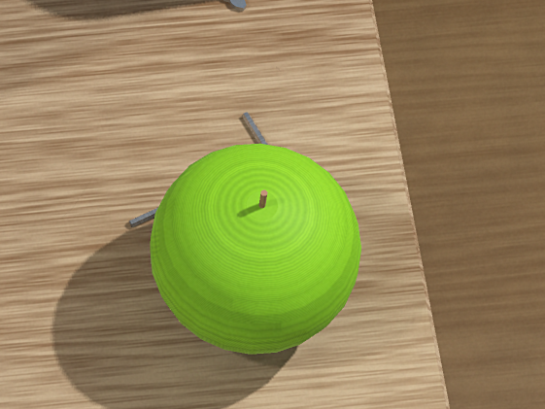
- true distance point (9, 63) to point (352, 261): 0.18 m
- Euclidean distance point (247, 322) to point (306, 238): 0.04 m
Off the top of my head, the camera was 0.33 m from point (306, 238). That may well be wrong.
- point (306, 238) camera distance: 0.82 m
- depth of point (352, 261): 0.83 m
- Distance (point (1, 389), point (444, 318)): 0.87 m
